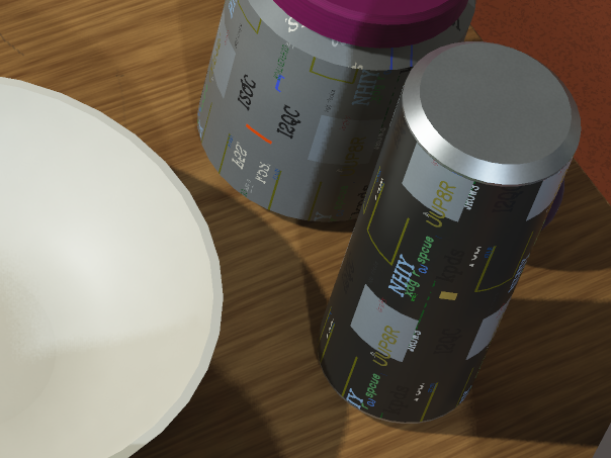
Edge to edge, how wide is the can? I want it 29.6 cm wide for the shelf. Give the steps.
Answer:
Depth ≈ 77.1 cm
Opposite edges: (364, 199), (523, 267)
Span in the image = sqrt((523 - 364)^2 + (267 - 199)^2) = 173 px
Focal length ≈ 2590 px
Actual span = depth * span in the image / focal length = 77.1 * 173 / 2590 = 5.1 cm
